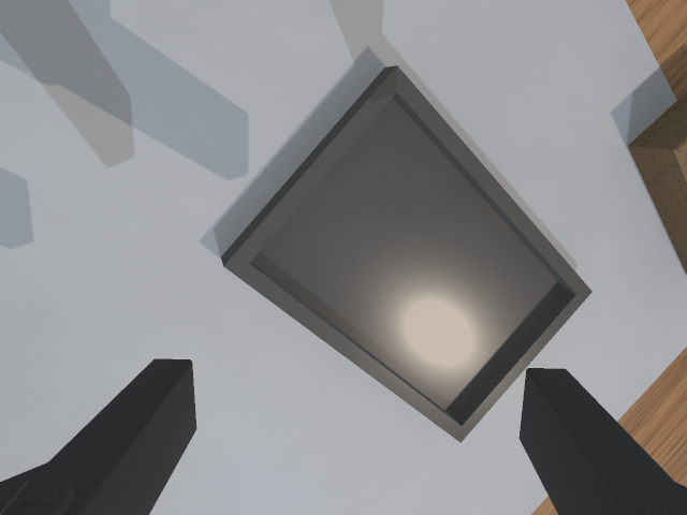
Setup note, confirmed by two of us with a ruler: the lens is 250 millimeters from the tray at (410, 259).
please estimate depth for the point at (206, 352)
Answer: About 235 millimeters.
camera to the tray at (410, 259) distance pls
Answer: 250 millimeters.
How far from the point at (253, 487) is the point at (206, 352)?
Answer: About 82 millimeters.
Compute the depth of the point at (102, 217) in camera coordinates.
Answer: About 205 millimeters.
